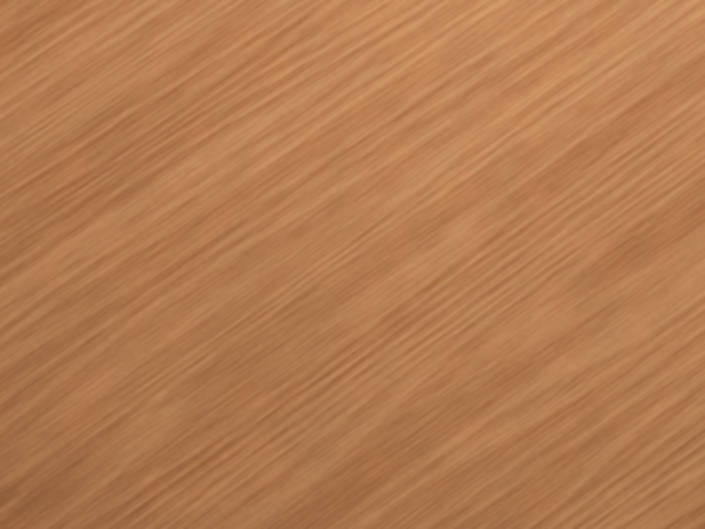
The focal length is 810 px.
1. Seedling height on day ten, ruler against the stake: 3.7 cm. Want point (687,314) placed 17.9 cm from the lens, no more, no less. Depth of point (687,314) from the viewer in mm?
232 millimetres
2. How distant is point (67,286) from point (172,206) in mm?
39 millimetres
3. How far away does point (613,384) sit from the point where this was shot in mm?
229 millimetres
